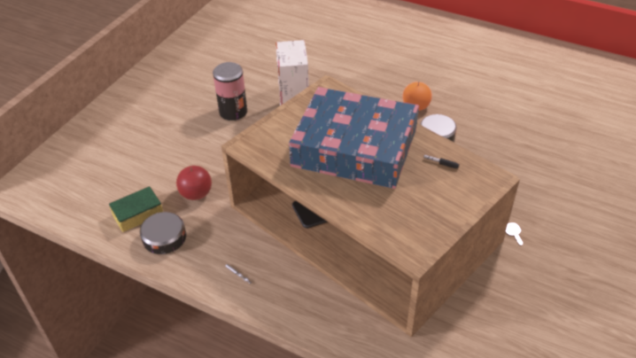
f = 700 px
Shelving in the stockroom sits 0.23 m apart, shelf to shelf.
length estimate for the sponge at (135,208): 0.09 m
